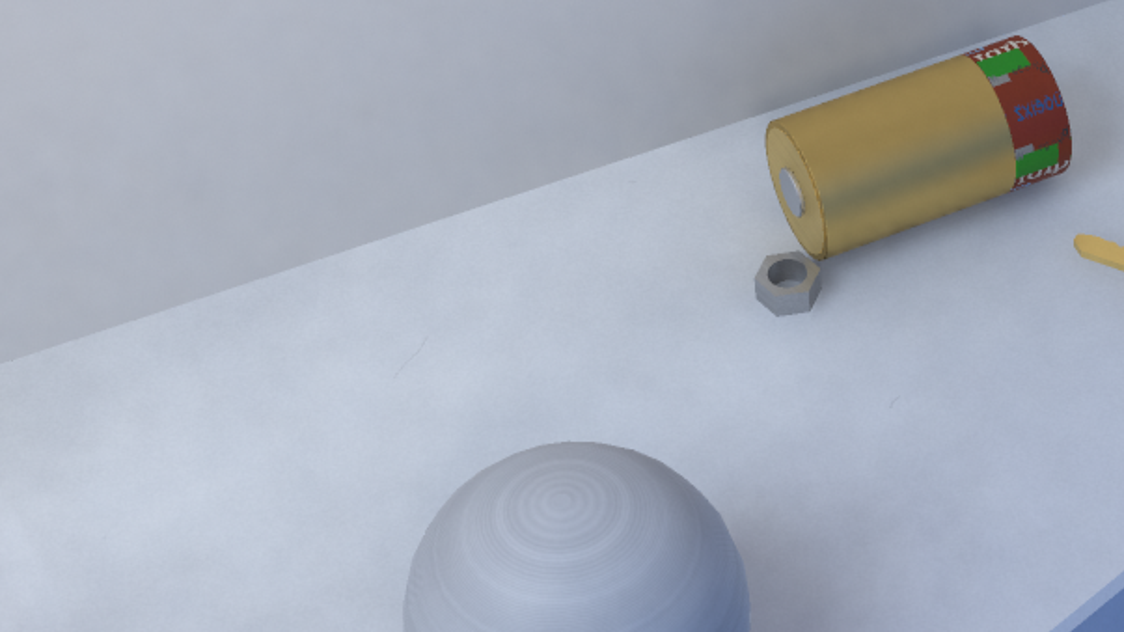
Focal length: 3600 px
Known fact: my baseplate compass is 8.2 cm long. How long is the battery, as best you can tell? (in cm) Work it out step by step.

Distance ~ 79.9 cm
Endpoints: (777, 197), (1060, 98)
Size in the image = sqrt((1060 - 777)**2 + (197 - 98)**2) = 300 px
Real size = distance * size in the image / focal length = 79.9 * 300 / 3600 = 6.7 cm
